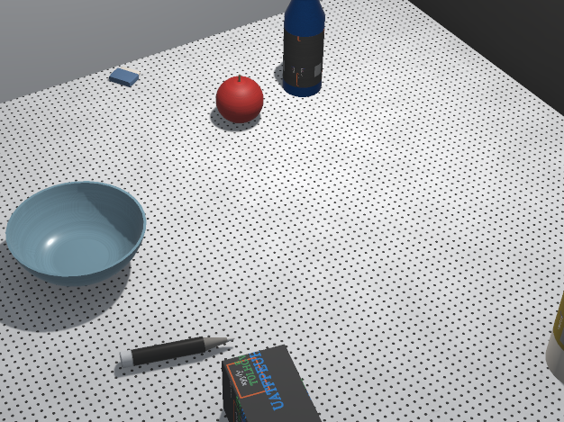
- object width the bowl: 14.6 cm
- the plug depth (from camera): 137.4 cm
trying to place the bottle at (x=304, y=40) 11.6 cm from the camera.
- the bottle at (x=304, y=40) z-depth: 129.6 cm
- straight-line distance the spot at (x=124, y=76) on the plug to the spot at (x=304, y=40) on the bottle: 24.9 cm
